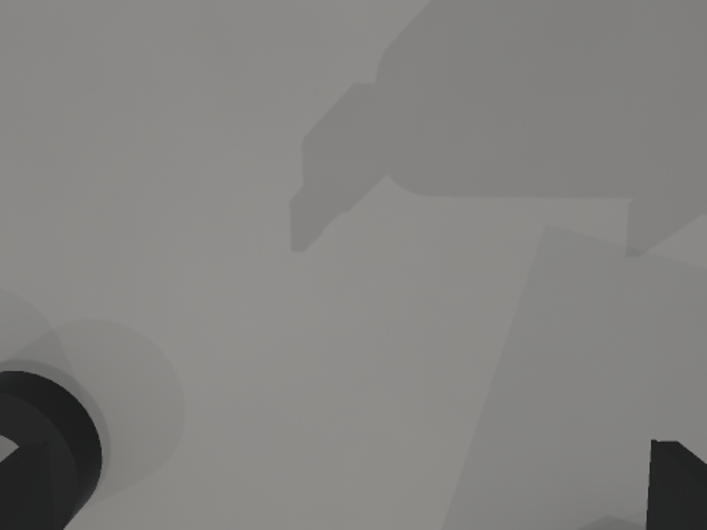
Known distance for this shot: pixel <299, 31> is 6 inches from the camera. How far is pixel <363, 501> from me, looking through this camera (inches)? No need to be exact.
7
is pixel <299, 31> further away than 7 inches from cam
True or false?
false
